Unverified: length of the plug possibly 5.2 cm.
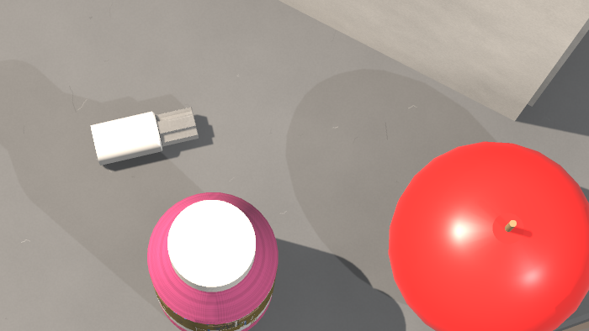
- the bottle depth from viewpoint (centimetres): 55.1
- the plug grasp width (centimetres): 1.6
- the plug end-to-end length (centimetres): 4
